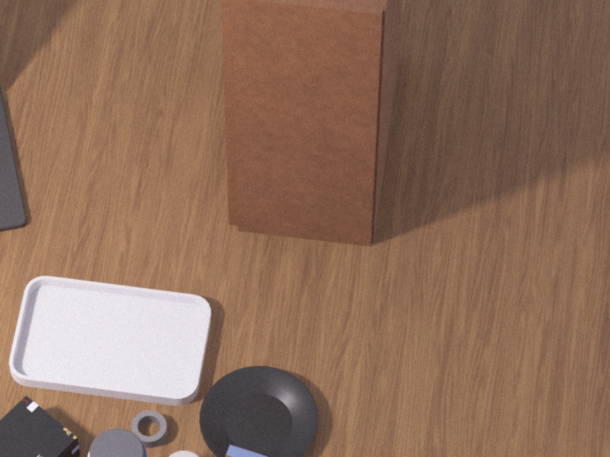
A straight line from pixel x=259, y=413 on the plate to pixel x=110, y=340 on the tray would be 0.24 meters long.
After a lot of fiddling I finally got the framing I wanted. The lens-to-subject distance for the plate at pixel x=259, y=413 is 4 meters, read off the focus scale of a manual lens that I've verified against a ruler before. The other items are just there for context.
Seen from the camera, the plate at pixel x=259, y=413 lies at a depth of 4 meters.
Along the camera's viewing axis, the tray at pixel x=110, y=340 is 4.06 meters out.
